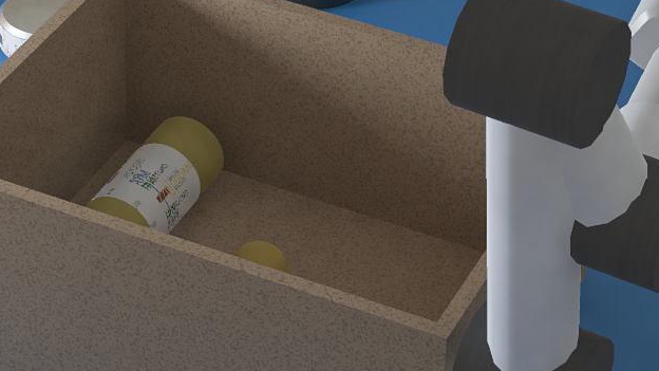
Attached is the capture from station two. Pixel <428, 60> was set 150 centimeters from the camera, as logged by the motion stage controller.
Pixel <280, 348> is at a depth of 134 centimeters.
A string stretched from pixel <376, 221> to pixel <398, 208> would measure 2 centimeters.
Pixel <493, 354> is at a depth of 122 centimeters.
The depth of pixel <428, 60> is 150 centimeters.
